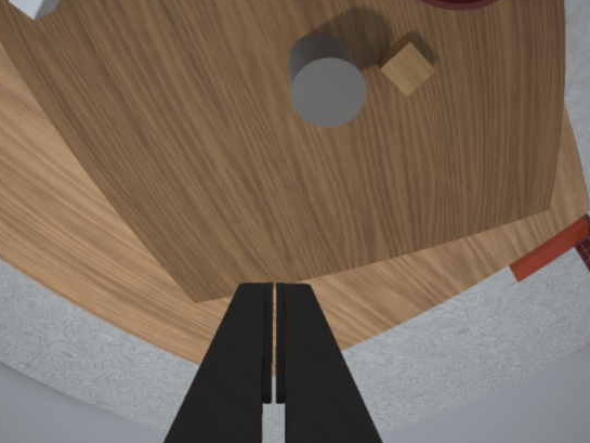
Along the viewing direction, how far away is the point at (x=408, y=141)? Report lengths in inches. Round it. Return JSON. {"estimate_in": 12}
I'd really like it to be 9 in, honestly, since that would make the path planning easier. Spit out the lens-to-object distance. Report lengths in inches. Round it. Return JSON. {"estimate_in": 12}
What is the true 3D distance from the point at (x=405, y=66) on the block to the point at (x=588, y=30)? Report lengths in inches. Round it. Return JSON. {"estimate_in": 57}
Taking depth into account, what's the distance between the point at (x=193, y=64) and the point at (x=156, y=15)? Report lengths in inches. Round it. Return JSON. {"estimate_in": 2}
